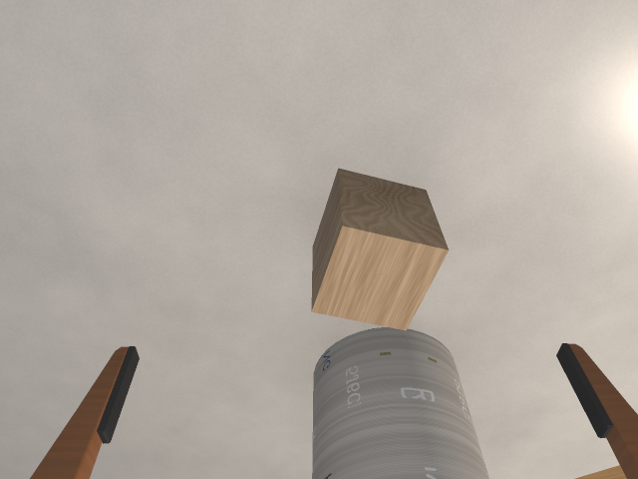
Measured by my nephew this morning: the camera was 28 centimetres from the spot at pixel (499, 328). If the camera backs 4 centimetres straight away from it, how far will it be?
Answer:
32 centimetres.
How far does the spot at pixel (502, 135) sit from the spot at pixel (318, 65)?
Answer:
9 centimetres.
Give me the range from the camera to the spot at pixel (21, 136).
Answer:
21 centimetres.
